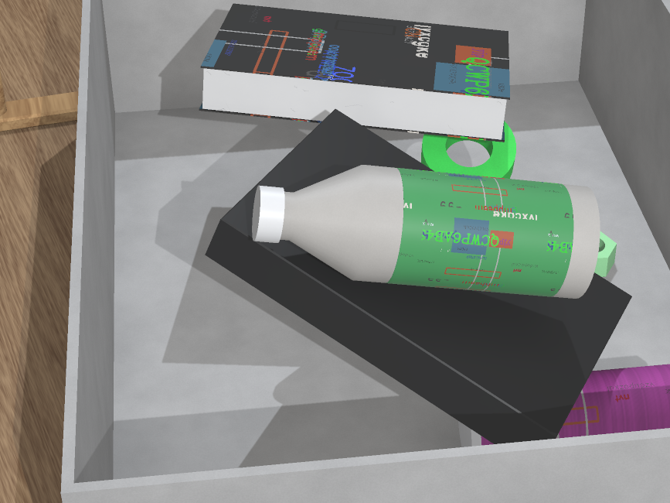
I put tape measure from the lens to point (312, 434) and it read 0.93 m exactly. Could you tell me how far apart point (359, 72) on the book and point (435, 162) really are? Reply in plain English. Straight line: 0.08 m.
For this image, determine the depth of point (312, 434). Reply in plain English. 0.93 m.
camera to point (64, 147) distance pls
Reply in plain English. The camera is 1.2 m from point (64, 147).
